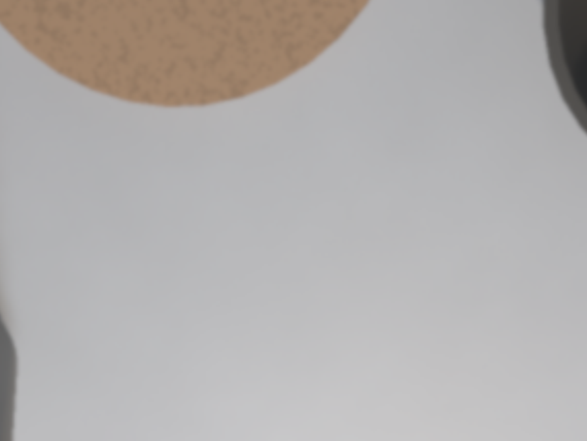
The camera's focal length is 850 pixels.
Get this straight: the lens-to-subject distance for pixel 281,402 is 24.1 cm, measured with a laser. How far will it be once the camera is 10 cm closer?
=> 14.1 cm.
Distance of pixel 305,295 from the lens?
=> 22.8 cm.
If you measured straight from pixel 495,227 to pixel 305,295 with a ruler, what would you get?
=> 5.2 cm.
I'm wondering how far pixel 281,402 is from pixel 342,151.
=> 7.6 cm.
